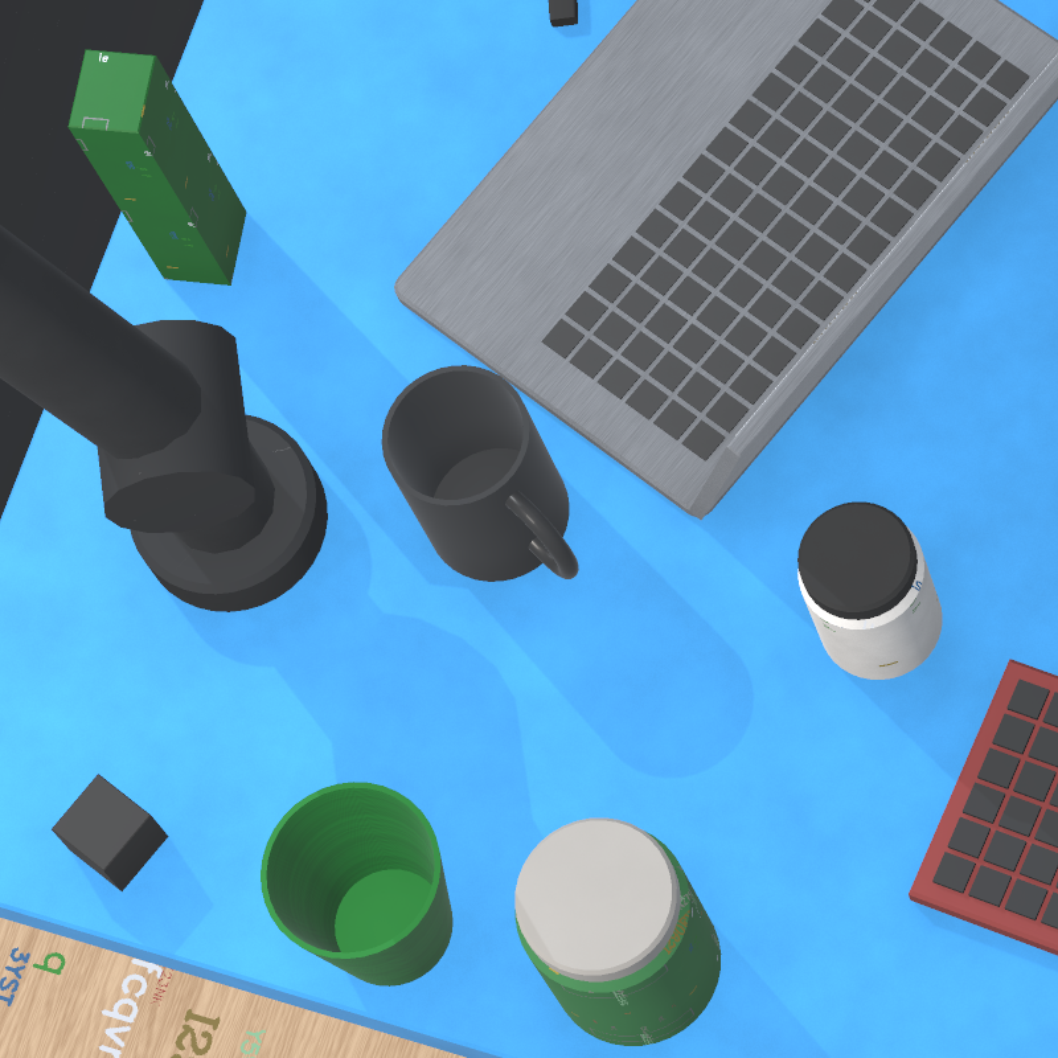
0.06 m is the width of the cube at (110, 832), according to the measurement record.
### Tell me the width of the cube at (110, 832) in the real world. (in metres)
0.06 m

